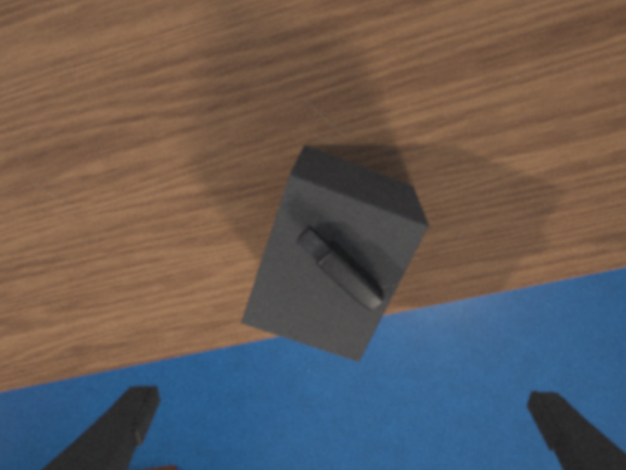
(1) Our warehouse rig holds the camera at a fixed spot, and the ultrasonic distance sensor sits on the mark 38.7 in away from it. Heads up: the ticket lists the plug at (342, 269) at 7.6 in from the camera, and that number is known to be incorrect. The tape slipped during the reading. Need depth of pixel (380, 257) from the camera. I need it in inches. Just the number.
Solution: 7.6
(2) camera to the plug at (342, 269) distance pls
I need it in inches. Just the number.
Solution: 7.2
